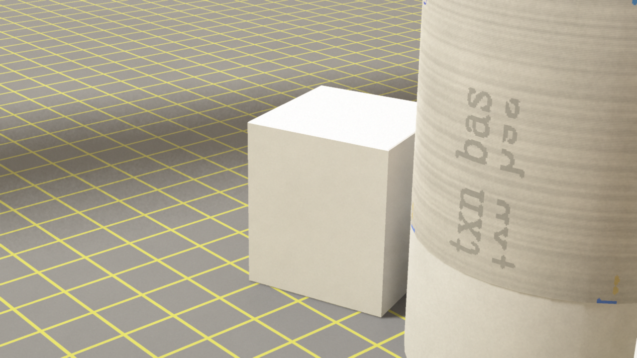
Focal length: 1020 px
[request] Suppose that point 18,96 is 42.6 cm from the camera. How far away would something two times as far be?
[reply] 85.2 cm
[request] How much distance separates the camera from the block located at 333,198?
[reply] 25.3 cm
